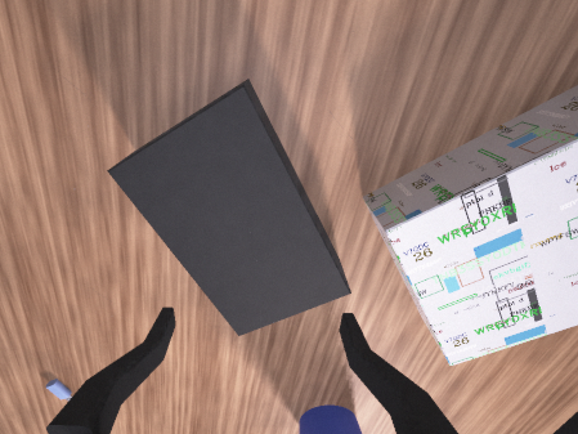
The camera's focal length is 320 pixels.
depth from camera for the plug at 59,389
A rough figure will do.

About 27 cm

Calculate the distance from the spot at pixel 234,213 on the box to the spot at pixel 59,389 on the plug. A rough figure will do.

About 27 cm

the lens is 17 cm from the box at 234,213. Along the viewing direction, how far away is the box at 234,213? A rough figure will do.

17 cm

